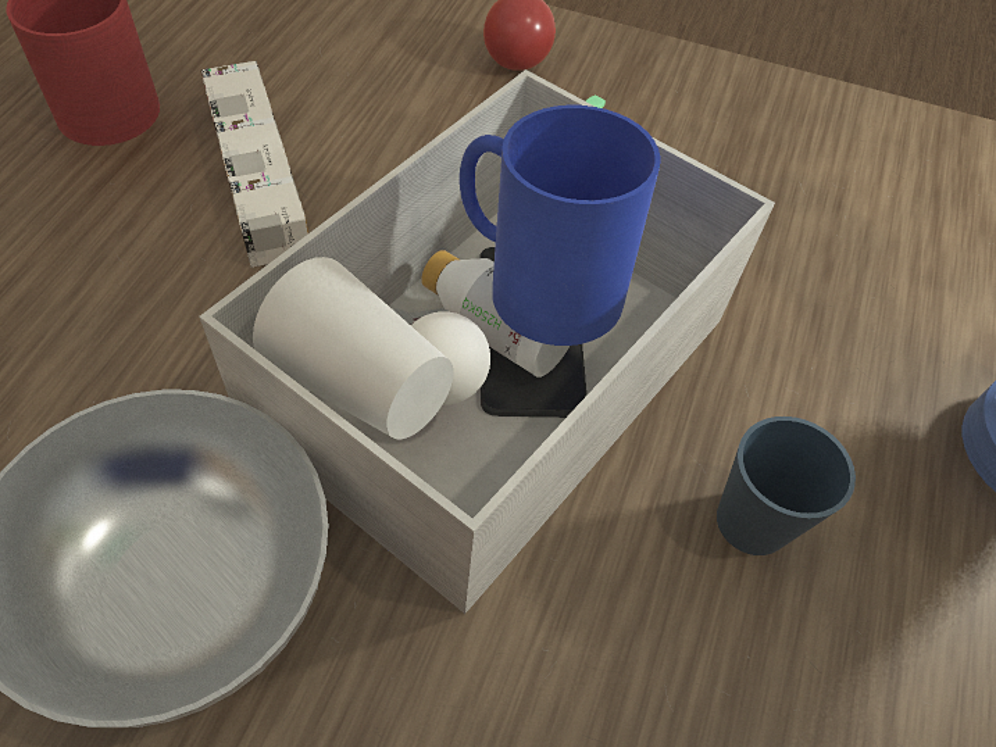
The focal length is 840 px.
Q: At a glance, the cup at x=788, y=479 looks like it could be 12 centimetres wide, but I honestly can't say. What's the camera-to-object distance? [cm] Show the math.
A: True size: about 8.5 cm
Opposite edges: (717, 519), (836, 440)
Size in the image = sqrt((836 - 717)^2 + (519 - 440)^2) = 143 px
Depth = focal length * true size / size in the image = 840 * 8.5 / 143 = 49.9 cm
